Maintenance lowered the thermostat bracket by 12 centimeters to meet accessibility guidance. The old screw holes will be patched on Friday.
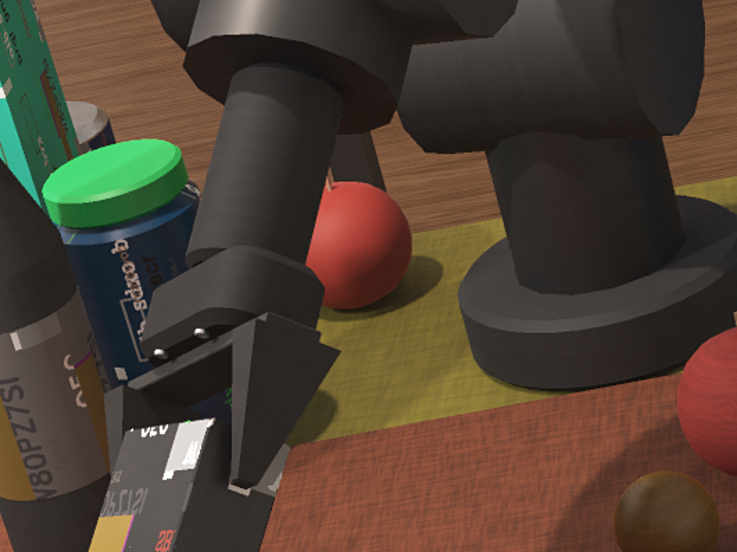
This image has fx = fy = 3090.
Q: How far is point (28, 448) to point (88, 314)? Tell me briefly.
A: Around 7.7 centimeters, point to point.
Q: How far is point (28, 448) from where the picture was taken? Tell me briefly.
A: Around 126 centimeters.
